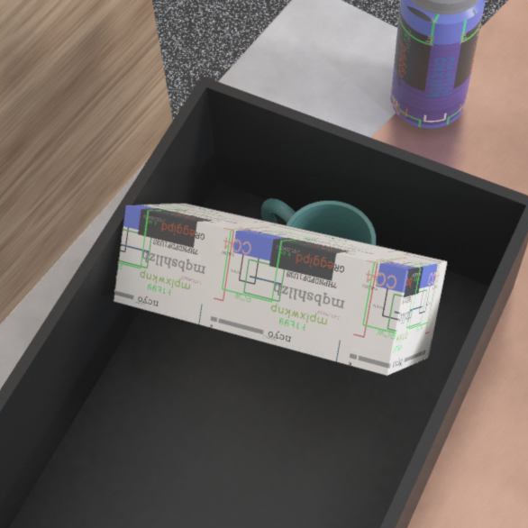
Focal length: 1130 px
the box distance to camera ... 0.719 meters.
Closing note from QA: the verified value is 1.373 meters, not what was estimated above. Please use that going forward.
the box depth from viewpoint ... 1.373 meters.
